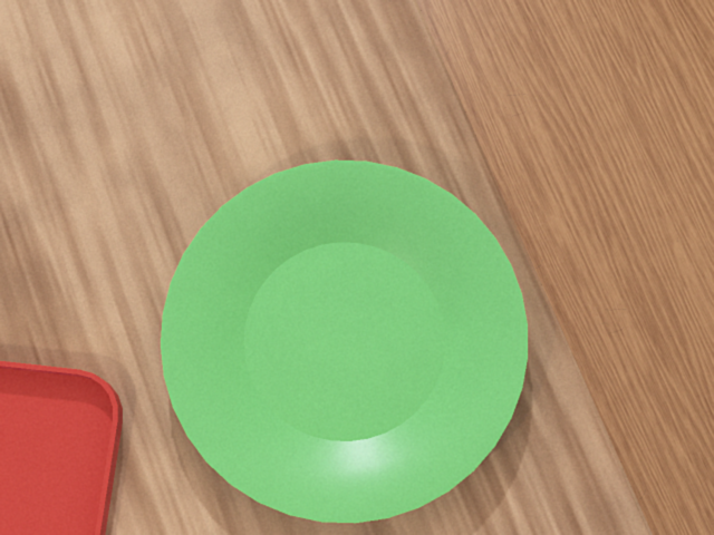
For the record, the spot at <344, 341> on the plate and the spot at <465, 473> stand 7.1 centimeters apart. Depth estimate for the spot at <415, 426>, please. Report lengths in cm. approximately 43.8 centimeters
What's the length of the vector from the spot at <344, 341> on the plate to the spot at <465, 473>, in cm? 7.1 centimeters
